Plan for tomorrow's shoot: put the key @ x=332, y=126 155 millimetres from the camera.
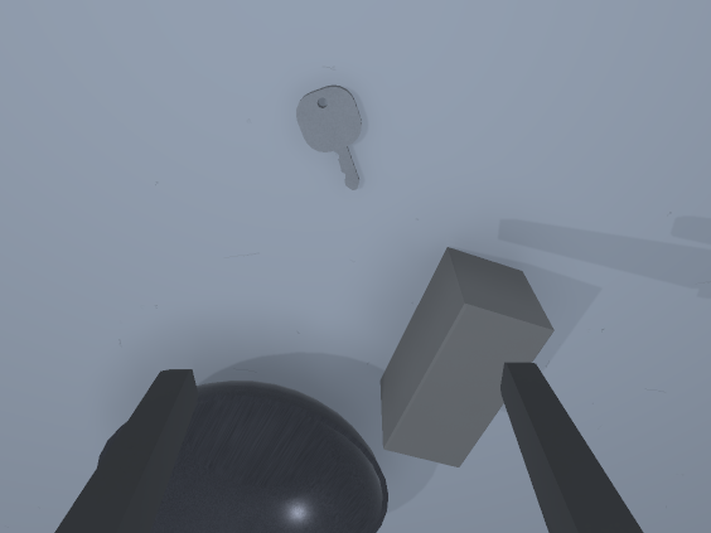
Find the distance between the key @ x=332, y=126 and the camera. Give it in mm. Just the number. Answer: 197
